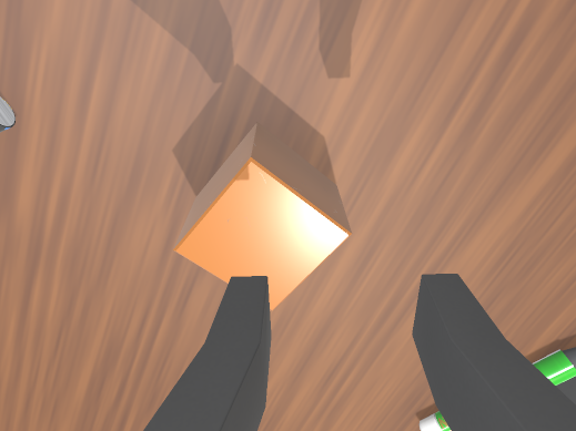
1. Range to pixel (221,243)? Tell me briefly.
Close to 14.5 cm.
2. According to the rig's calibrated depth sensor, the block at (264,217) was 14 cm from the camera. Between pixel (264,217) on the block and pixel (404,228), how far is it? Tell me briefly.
8.7 cm
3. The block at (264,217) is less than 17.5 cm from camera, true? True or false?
true
